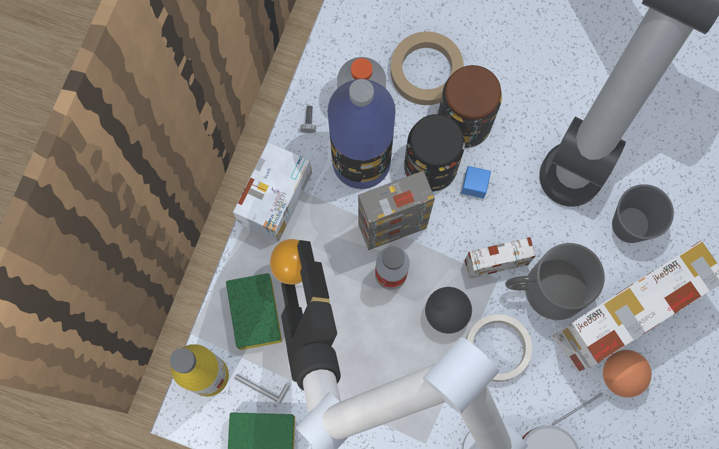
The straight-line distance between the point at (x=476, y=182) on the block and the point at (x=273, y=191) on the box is 30 cm.
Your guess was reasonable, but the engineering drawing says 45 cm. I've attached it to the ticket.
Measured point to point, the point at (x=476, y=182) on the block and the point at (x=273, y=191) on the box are 45 cm apart.
